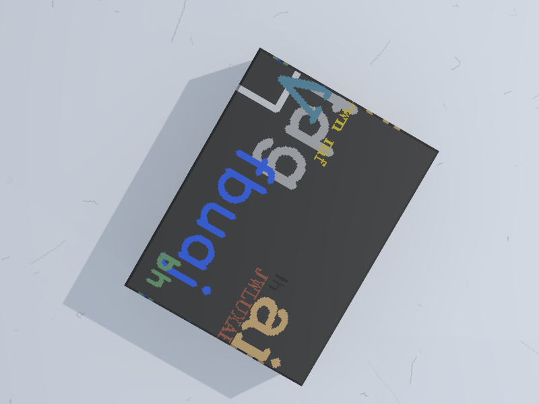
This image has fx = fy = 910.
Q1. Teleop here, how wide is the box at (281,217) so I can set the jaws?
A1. 2.4 inches.

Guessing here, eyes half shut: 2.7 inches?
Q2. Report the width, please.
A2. 2.4 inches.

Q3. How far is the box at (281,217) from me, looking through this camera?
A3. 10.7 inches.

